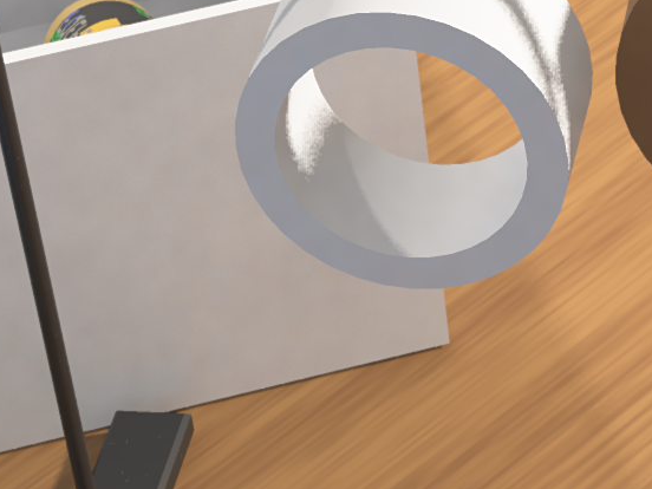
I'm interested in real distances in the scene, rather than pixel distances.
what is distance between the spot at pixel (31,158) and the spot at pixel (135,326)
~88 mm
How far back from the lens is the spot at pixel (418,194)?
~932 mm
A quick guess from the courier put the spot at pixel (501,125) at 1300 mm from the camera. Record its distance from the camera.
~1287 mm
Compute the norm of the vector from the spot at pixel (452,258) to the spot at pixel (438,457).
~228 mm
